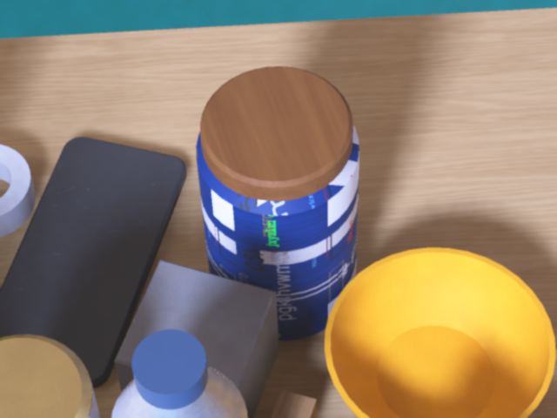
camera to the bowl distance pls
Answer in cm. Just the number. 82.8
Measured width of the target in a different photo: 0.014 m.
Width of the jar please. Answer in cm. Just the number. 7.6
